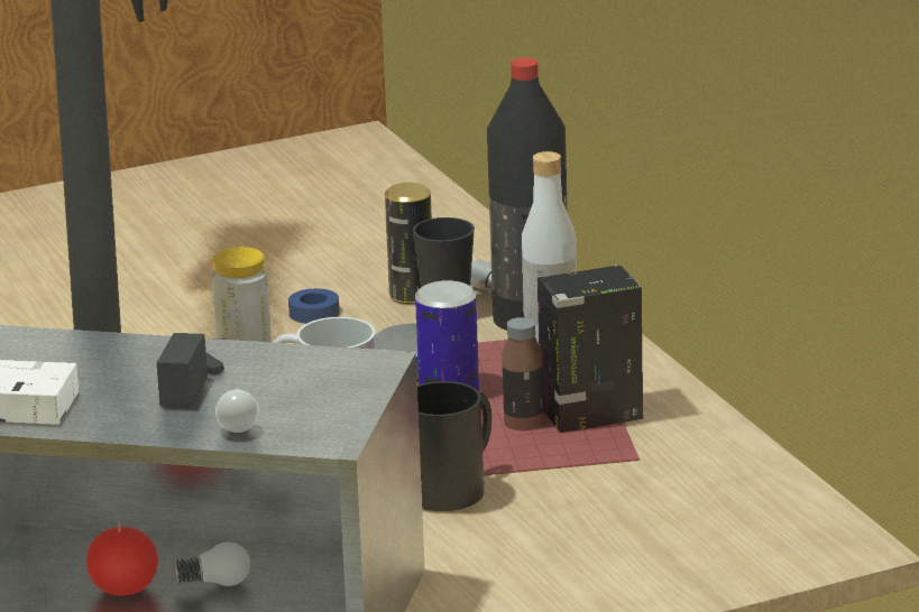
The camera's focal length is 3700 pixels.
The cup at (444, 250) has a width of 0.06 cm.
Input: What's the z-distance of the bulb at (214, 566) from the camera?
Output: 3.61 m
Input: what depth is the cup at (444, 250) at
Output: 4.17 m
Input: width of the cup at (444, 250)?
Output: 0.06 cm can't be right. It looks like about 0.06 m.
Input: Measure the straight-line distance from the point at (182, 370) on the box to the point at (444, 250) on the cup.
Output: 0.75 m
